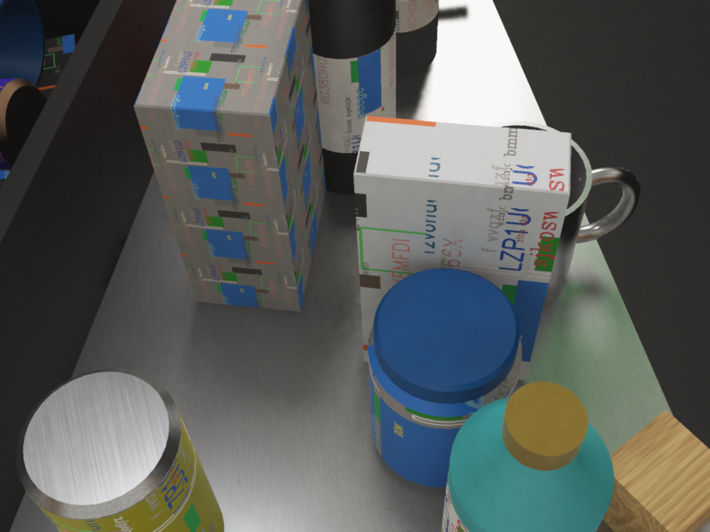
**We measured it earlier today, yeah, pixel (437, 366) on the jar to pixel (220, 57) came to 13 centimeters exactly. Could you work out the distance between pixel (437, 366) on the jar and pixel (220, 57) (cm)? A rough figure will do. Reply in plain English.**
The direct distance between pixel (437, 366) on the jar and pixel (220, 57) works out to 13 centimeters.

